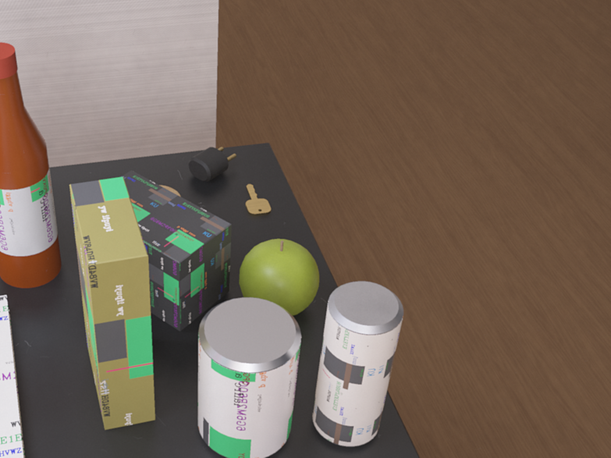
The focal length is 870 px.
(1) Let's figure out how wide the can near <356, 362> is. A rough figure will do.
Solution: Approximately 0.05m.
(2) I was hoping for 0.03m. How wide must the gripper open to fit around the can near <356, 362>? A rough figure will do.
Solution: Approximately 0.05m.
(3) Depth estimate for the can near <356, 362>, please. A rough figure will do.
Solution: Approximately 0.62m.
